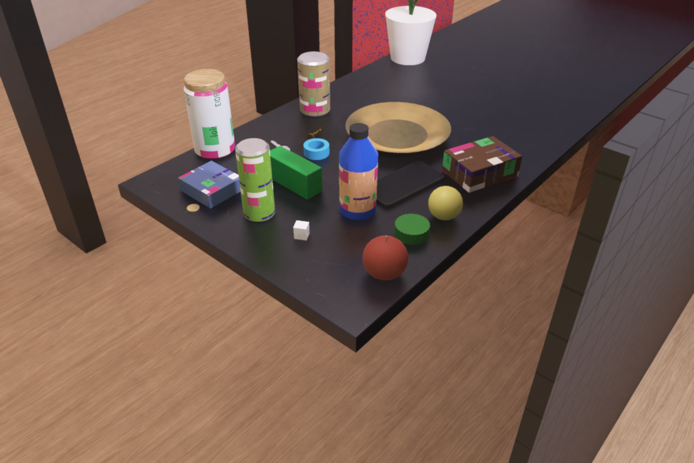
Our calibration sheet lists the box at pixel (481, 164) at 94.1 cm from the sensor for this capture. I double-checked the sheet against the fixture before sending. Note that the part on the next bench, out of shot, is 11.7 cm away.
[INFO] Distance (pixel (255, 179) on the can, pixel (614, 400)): 81.5 cm
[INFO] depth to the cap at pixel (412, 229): 84.8 cm
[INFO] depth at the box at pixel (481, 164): 94.1 cm
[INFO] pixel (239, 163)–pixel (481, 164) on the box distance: 37 cm
